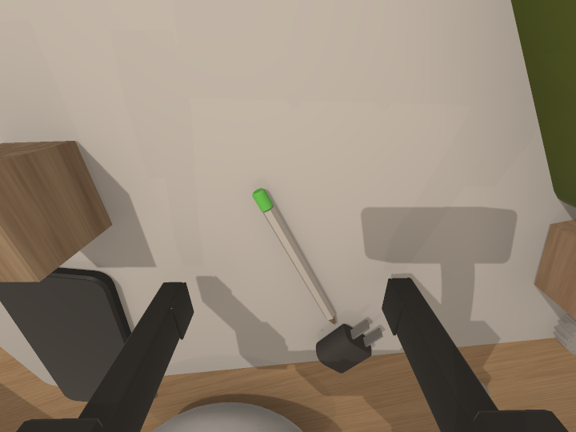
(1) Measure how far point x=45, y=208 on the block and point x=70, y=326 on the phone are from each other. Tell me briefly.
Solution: Looks like 4.7 inches.
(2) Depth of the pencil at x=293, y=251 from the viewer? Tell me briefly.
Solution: Roughly 5.4 inches.
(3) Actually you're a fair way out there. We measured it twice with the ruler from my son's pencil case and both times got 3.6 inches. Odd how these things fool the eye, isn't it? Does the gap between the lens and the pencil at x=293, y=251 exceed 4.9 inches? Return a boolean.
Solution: false
